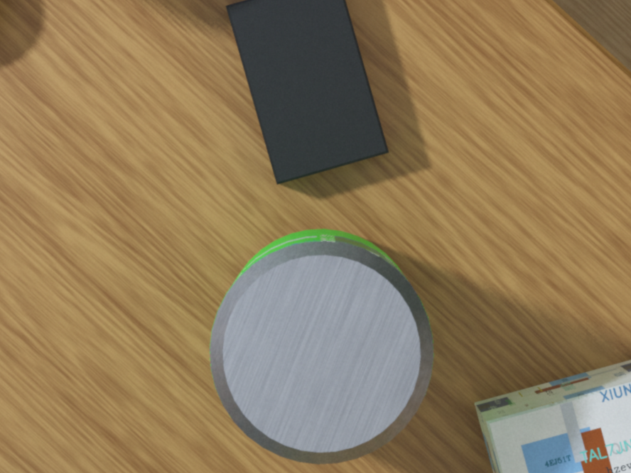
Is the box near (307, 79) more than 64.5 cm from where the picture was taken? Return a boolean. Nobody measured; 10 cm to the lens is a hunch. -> true
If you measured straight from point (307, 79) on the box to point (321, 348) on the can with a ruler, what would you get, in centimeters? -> around 13 cm
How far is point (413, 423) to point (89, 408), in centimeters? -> around 11.1 cm
